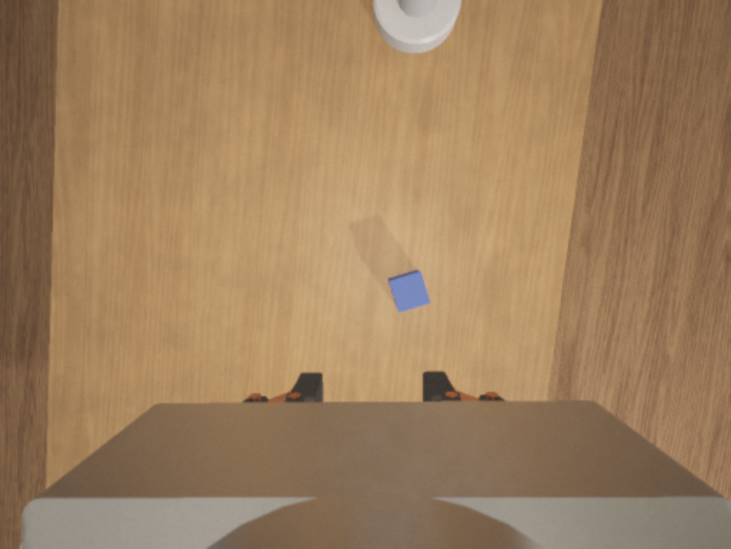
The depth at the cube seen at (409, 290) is 358 mm.
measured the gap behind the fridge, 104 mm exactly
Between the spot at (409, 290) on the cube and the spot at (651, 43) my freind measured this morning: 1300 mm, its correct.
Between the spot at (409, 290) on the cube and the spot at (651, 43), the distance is 1300 mm.
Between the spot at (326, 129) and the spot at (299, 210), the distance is 96 mm.
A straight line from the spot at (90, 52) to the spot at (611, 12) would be 1365 mm long.
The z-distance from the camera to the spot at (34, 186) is 1125 mm.
